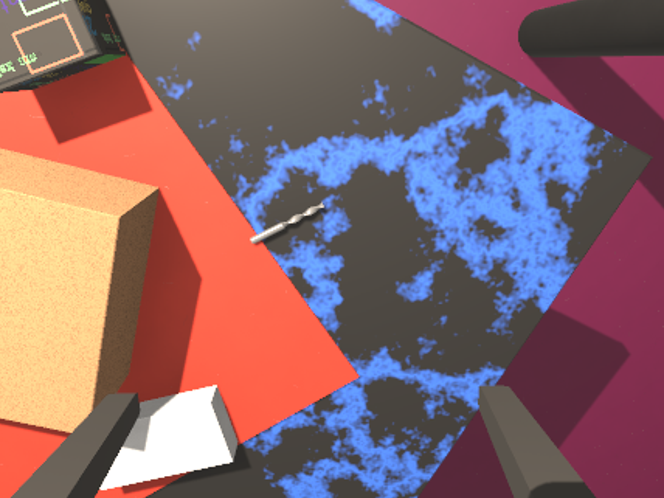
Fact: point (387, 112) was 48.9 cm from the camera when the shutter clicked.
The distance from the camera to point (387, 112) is 48.9 cm.
